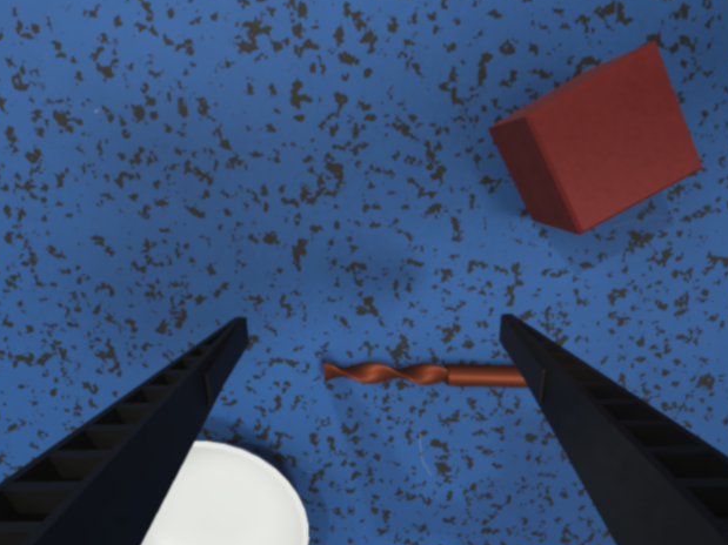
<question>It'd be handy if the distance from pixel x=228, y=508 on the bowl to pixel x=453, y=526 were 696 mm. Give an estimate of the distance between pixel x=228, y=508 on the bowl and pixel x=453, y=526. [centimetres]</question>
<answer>roughly 12.8cm</answer>
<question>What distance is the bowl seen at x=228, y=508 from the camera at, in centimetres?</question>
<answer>roughly 23.8cm</answer>
